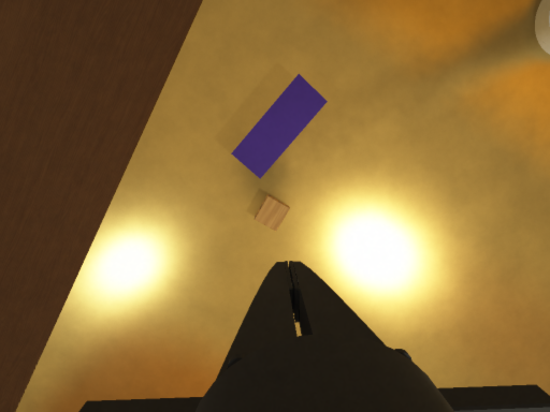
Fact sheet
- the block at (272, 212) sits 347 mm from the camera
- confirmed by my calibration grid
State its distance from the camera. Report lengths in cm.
34.7cm
